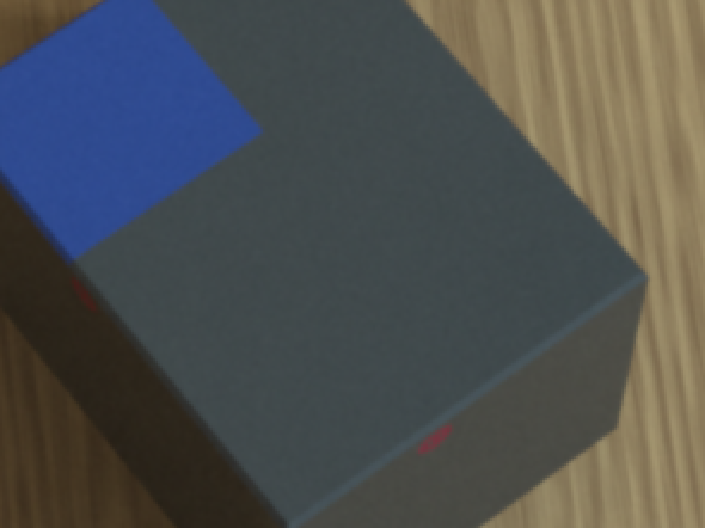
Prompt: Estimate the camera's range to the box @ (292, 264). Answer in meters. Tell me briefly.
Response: About 0.429 m from the camera.

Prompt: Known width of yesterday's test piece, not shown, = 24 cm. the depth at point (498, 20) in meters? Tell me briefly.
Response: Somewhere near 0.498 m.

